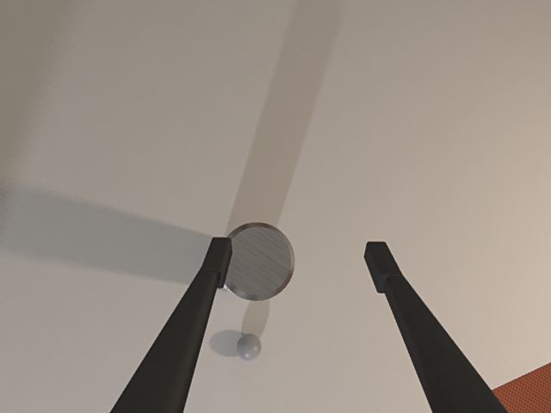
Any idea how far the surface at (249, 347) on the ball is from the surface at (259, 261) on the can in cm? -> 13.3
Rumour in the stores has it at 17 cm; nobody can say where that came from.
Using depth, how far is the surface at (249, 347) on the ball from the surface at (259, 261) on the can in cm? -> 13.3
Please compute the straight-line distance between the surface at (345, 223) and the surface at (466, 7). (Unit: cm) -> 47.9
